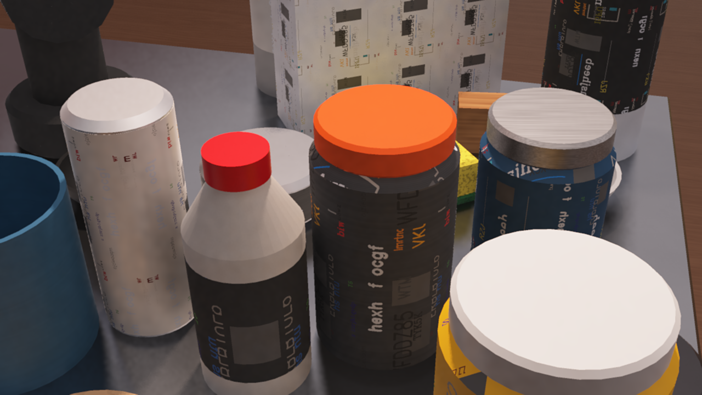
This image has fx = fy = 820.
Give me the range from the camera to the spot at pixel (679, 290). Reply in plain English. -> Along the camera's viewing axis, the spot at pixel (679, 290) is 47.5 centimetres out.
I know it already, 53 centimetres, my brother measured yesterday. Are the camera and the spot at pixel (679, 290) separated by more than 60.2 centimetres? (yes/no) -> No.
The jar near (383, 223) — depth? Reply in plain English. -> The camera sees the jar near (383, 223) at a depth of 40.8 centimetres.
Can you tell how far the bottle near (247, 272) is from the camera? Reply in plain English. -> The distance between the lens and the bottle near (247, 272) is 40.2 centimetres.
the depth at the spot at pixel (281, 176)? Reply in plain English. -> The range from the camera to the spot at pixel (281, 176) is 57.6 centimetres.
